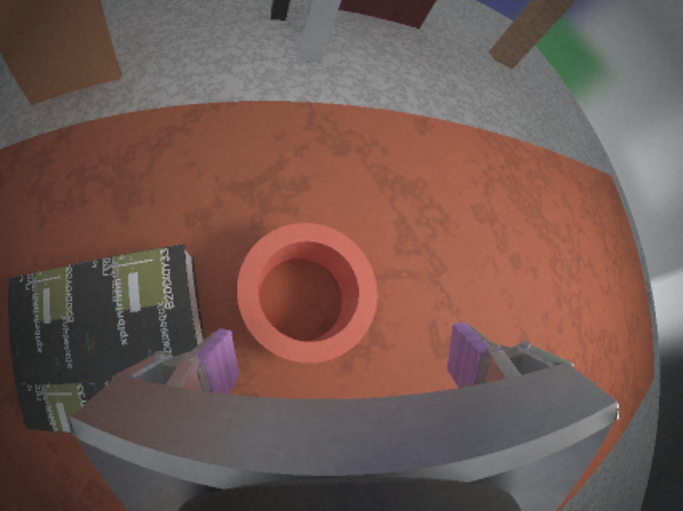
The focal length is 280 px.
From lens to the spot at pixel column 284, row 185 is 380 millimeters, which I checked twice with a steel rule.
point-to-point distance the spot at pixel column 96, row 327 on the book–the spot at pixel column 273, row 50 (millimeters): 2181
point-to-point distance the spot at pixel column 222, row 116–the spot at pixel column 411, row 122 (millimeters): 342
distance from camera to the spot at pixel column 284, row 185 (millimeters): 380
